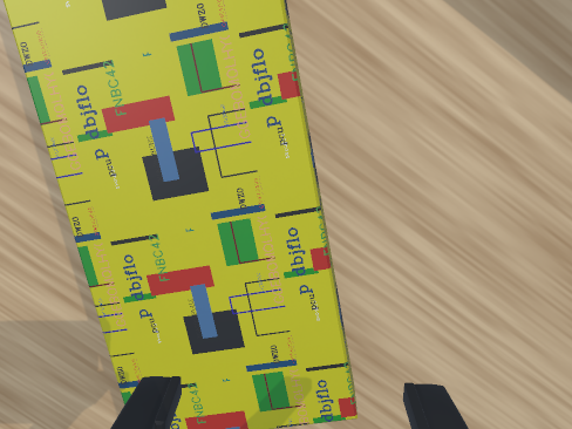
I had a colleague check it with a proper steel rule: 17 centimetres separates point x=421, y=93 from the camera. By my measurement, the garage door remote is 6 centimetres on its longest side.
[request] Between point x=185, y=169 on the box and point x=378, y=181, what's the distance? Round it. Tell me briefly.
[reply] 6 centimetres
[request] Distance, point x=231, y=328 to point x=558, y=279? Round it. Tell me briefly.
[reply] 11 centimetres
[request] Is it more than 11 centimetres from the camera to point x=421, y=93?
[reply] yes
